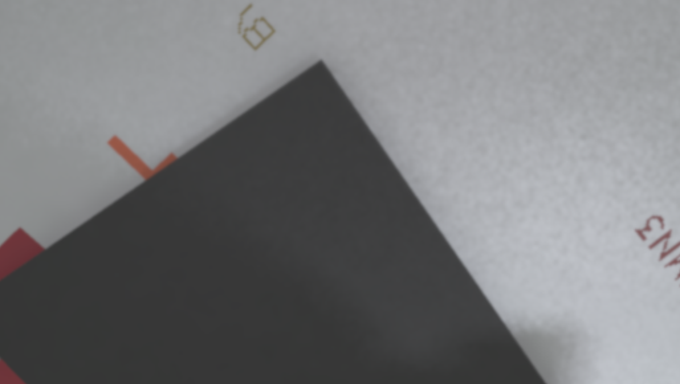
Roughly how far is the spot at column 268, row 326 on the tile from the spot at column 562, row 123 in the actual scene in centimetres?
7.2 cm

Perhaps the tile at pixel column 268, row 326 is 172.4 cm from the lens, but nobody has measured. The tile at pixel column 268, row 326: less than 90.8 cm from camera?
Yep

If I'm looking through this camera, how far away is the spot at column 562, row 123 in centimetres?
12.7 cm

